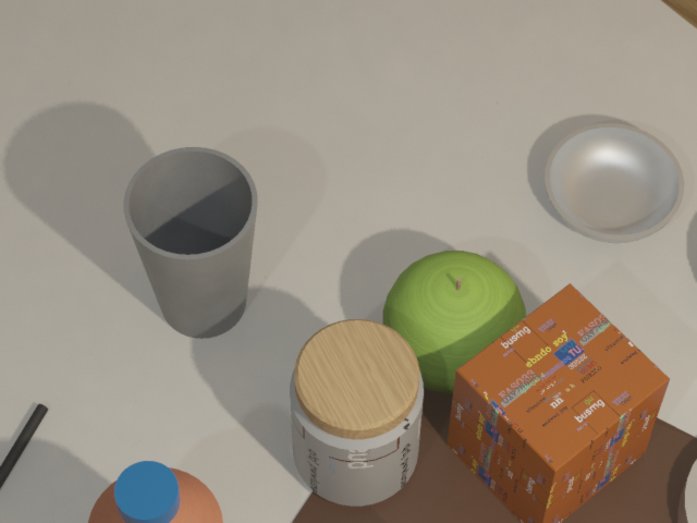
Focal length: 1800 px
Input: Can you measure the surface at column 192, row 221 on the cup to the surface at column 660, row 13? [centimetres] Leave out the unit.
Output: 35.7
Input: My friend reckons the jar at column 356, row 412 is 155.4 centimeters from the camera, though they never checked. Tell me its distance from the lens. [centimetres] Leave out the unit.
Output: 92.5
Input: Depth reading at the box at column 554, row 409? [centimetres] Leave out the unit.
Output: 93.2
